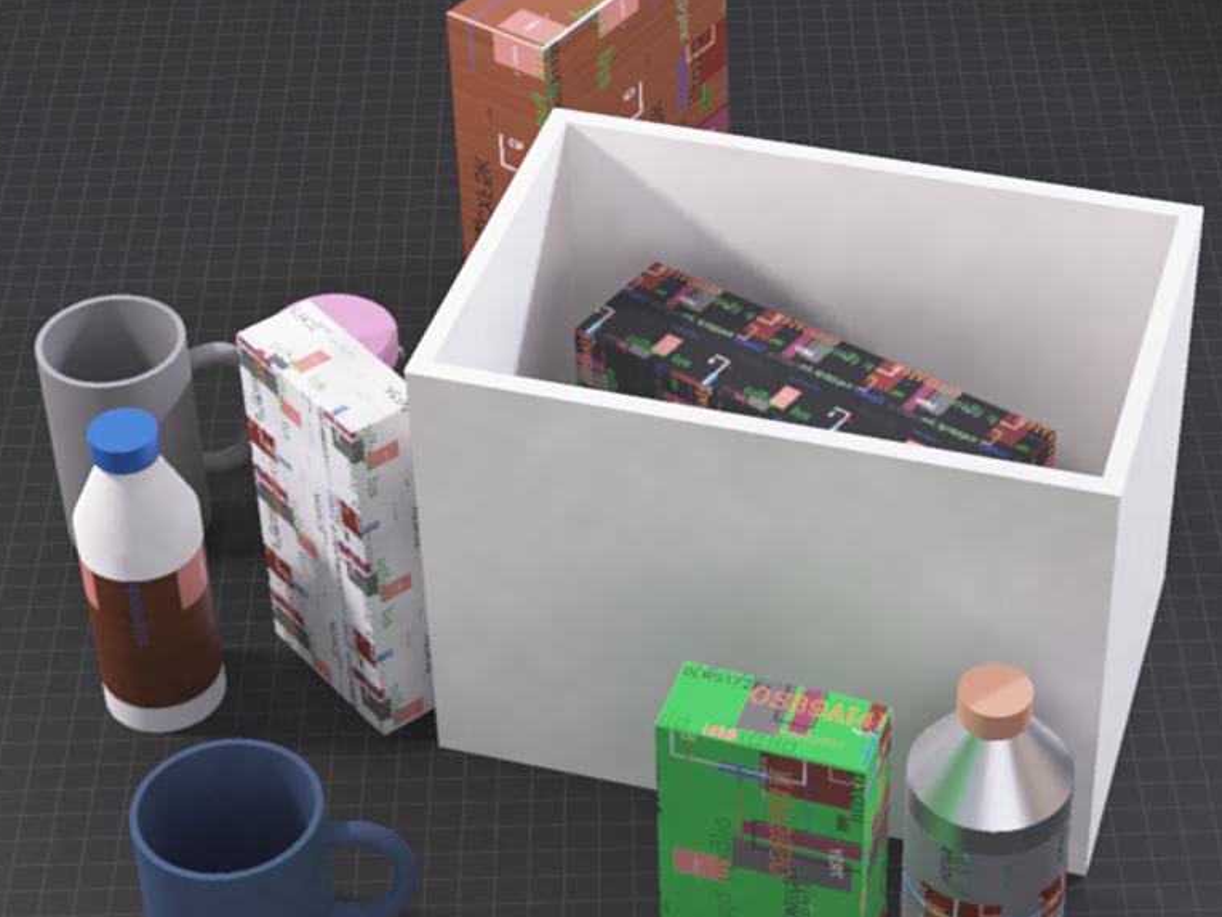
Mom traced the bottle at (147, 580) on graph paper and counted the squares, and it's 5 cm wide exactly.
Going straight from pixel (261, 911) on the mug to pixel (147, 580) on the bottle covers 17 cm.
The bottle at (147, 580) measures 5 cm across.
